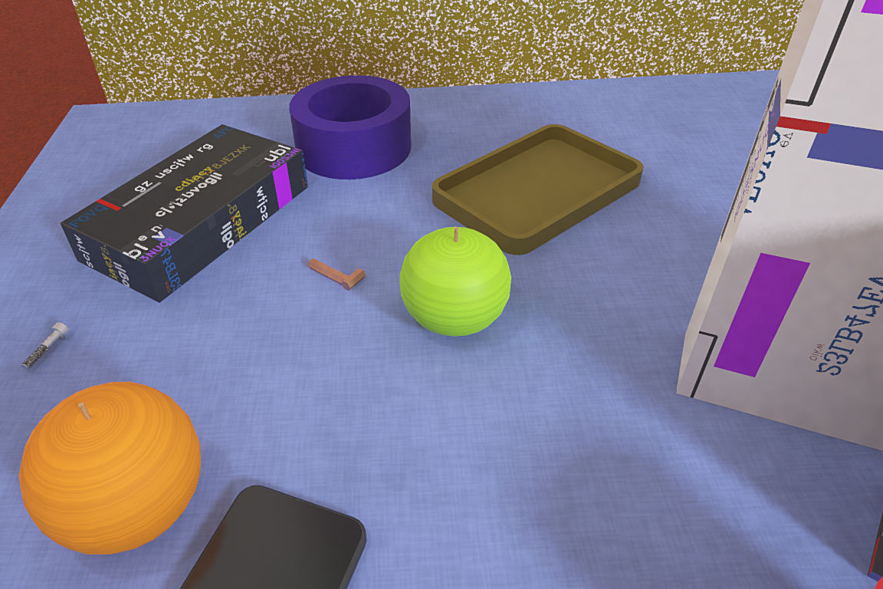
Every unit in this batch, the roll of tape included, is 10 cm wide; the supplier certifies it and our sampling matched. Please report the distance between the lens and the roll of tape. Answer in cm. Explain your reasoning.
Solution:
Real span = 10.0 cm (given)
Opposite edges: (293, 130), (410, 124)
Span in pixels = √((410 − 293)² + (130 − 124)²) = 117 px
Focal length ≈ 670 px
Distance = focal length × real span / span in pixels = 670 × 10.0 / 117 = 57.3 cm
